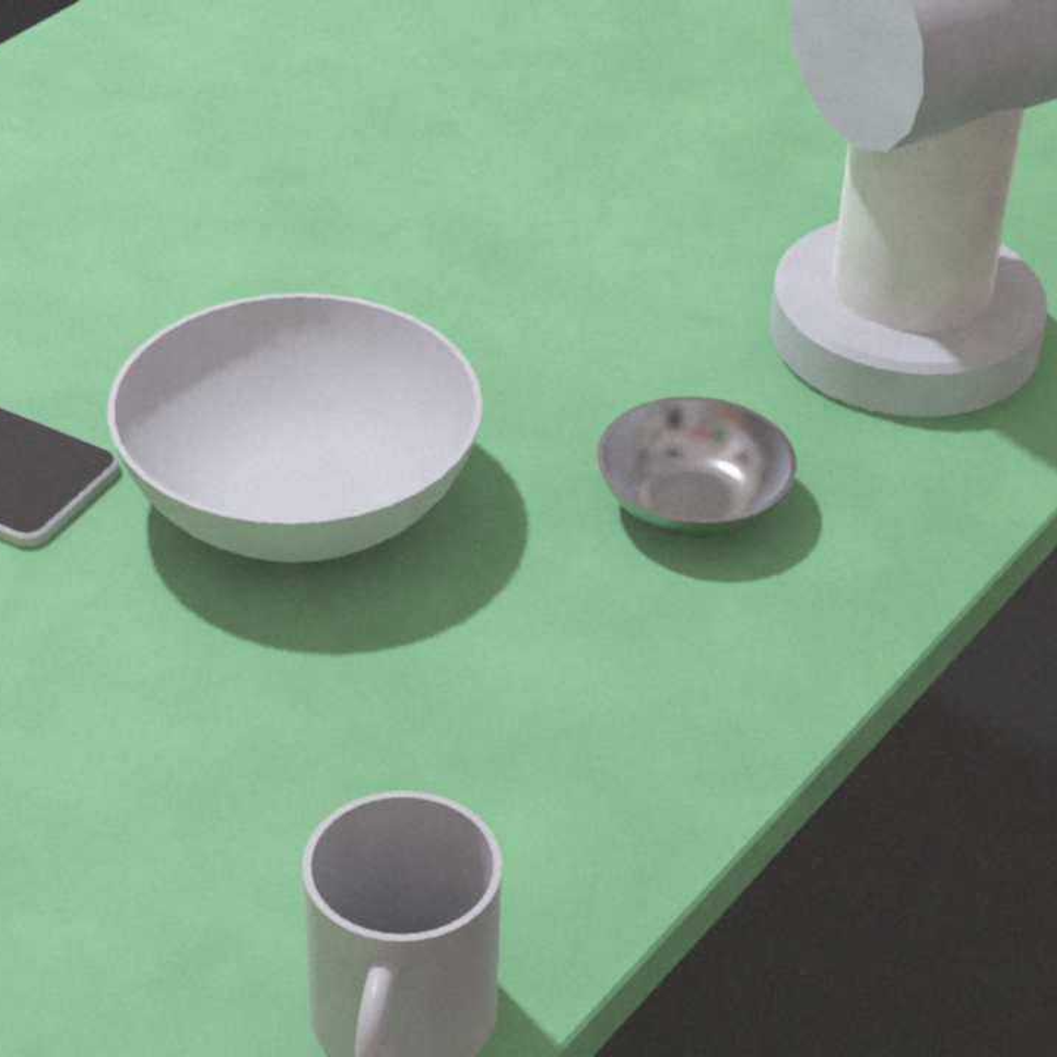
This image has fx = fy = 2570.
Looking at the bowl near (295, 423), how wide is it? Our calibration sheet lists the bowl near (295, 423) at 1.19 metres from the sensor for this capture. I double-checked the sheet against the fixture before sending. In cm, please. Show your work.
Distance ≈ 119.0 cm (your figure)
Edge pixels: (110, 427), (477, 427)
Apparent size = 477 − 110 = 367 px
Real size = distance × apparent size ÷ focal length = 119.0 × 367 ÷ 2570 = 17.0 cm
